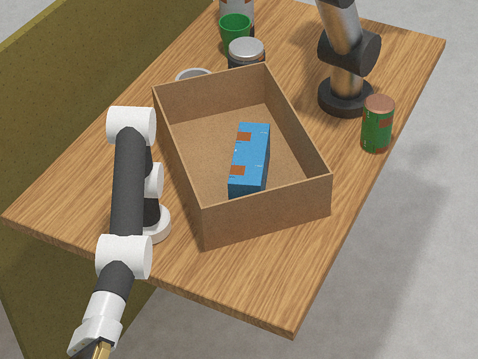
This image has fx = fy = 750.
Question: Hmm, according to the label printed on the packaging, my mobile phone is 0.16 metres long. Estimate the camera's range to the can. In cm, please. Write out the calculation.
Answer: Physical size: about 6.4 cm
Edges: (362, 121), (392, 125)
Size in the image = sqrt((392 - 362)^2 + (125 - 121)^2) = 30 px
Distance from the camera = focal length * physical size / size in the image = 750 * 6.4 / 30 = 160.0 cm
